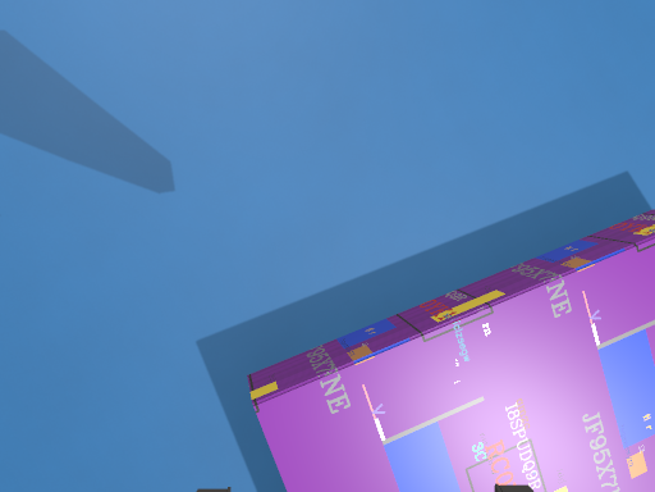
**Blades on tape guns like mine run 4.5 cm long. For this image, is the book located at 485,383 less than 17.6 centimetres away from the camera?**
no

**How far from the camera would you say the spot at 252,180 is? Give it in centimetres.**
24.1

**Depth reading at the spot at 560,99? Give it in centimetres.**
26.5

